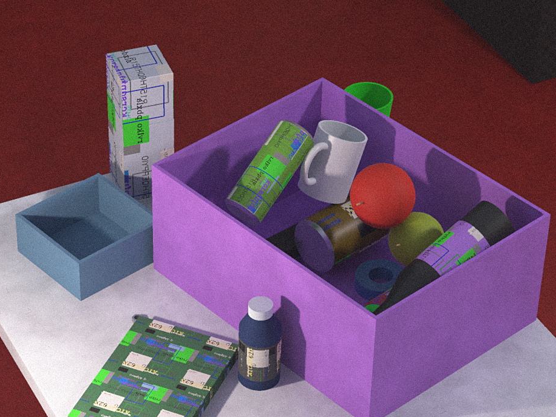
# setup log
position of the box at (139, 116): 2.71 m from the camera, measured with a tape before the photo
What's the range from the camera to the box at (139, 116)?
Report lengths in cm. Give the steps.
Distance ~ 271.0 cm (from the question)
No estimate is needed, so the answer is 271.0 cm.
